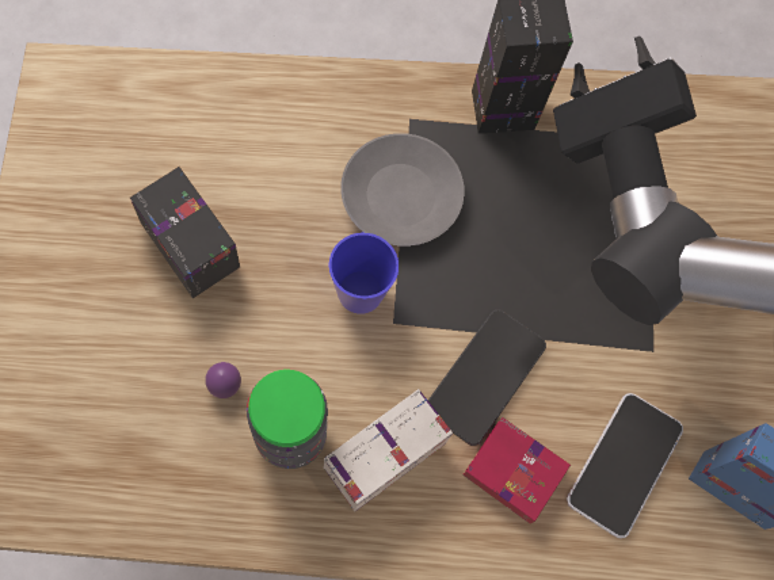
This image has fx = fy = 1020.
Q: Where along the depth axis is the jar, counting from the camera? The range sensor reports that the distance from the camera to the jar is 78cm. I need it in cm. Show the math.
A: Distance from the camera = 78.0 cm, as given
Answer: 78.0 cm
